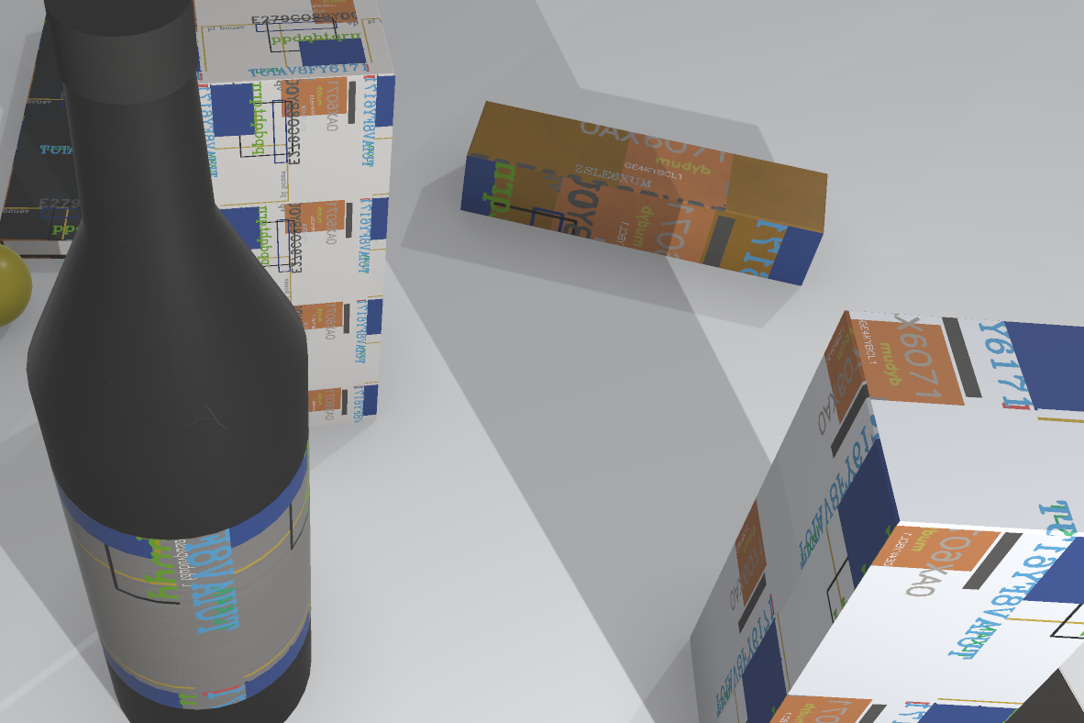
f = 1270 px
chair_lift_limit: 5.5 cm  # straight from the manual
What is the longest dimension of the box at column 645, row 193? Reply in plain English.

Along its longest axis, the box at column 645, row 193 measures 17.8 cm.

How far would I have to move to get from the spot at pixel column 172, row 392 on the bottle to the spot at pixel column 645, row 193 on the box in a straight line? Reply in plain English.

The straight-line distance between the spot at pixel column 172, row 392 on the bottle and the spot at pixel column 645, row 193 on the box is 36.3 cm.

